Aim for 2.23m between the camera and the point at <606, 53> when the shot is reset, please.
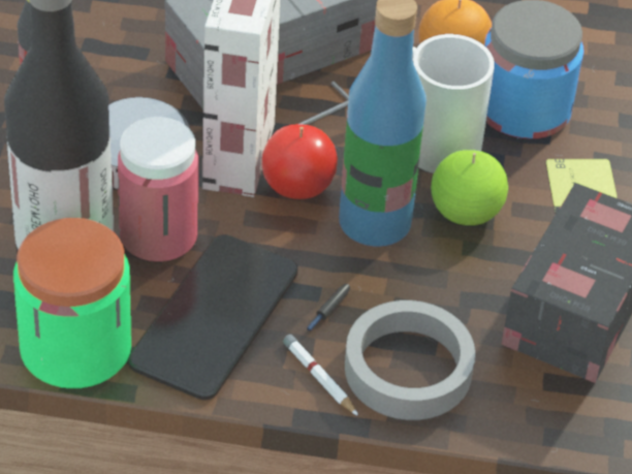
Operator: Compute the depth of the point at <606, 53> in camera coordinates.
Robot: 1.83m
